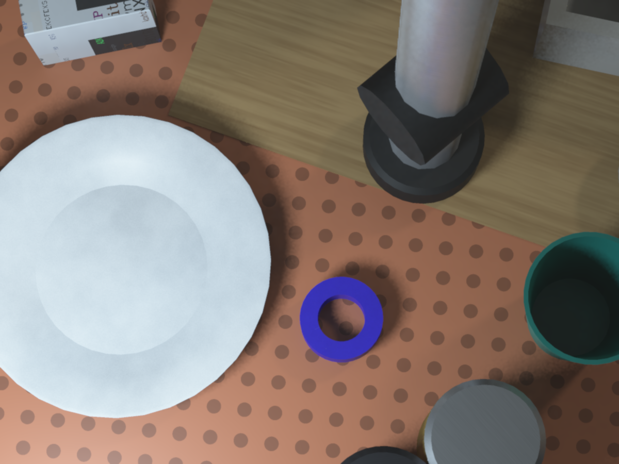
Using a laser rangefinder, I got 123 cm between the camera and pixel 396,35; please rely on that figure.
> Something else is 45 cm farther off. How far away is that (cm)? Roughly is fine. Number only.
168
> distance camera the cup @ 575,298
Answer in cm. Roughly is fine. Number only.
118
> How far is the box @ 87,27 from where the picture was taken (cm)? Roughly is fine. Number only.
117
